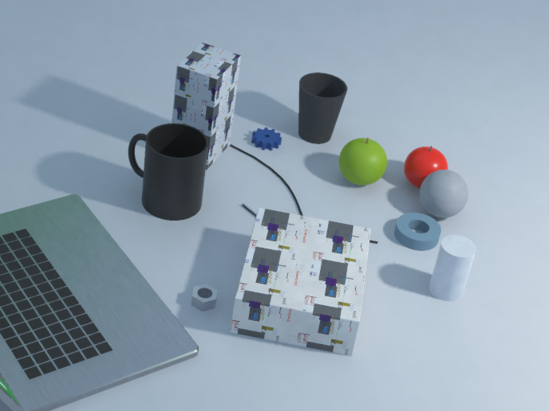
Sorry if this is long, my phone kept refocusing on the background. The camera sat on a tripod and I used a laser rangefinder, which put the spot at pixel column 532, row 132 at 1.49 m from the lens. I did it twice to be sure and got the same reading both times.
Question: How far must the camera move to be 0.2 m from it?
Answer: 1.29 m.

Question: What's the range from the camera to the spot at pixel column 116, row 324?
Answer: 1.1 m.

